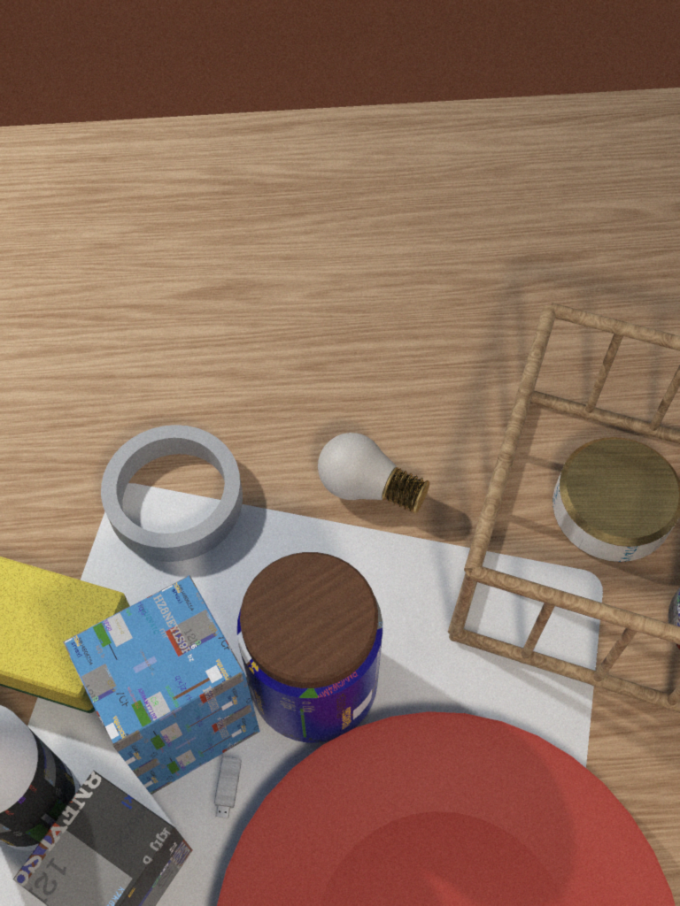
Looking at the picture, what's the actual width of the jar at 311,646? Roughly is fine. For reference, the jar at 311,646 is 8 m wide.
I think there's been a mix-up: it looks like 8 cm, not 8 m.
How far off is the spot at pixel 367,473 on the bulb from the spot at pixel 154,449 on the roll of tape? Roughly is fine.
~16 cm
